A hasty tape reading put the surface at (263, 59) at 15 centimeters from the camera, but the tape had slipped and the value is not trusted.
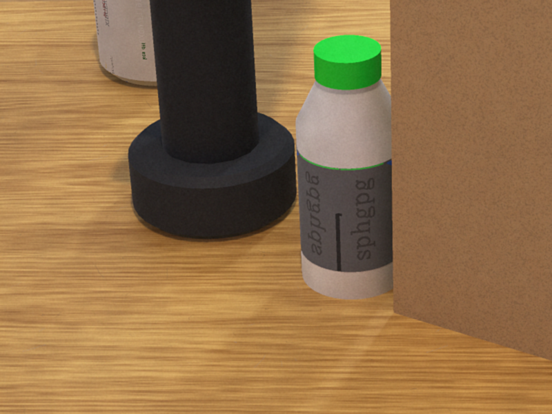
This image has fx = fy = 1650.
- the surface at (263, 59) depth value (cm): 100.1
